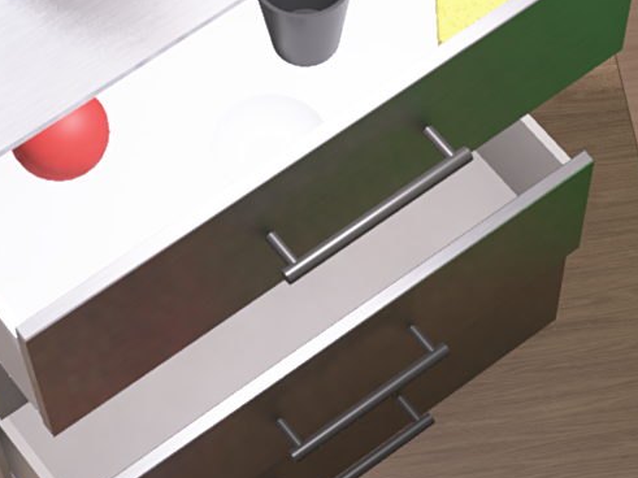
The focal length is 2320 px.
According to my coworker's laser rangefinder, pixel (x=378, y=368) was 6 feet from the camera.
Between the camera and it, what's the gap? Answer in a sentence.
That's 6 feet.

